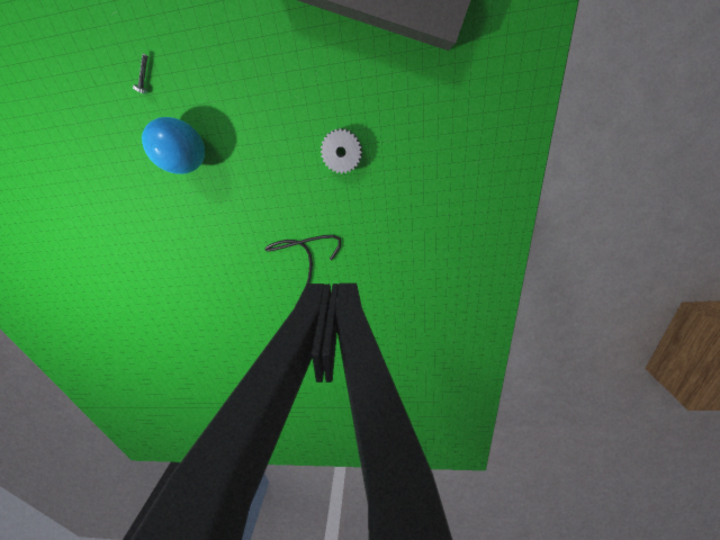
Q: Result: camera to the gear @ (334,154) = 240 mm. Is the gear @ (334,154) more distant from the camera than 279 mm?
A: No
